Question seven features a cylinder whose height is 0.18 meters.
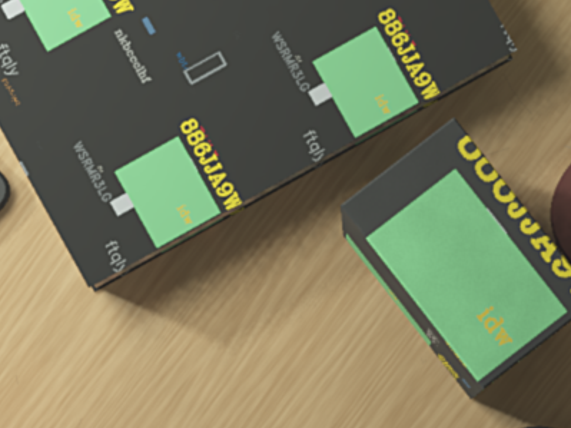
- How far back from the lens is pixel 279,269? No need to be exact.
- 1.6 meters.
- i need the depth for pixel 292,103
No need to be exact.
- 1.5 meters.
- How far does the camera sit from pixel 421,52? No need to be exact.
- 1.5 meters.
